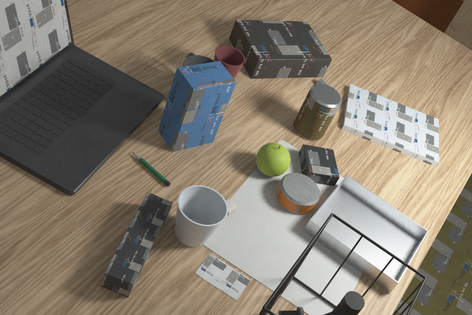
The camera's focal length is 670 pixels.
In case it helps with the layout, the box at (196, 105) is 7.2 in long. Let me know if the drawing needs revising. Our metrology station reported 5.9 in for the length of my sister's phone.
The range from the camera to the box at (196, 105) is 49.8 in.
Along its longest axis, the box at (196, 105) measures 7.2 in.
